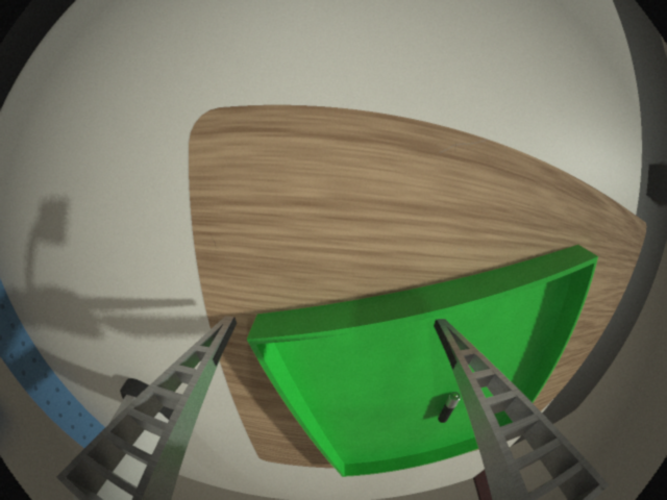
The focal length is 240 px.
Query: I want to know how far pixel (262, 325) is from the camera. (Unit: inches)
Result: 5 inches
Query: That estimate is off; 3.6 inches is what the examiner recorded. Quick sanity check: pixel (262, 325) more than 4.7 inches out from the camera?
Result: no
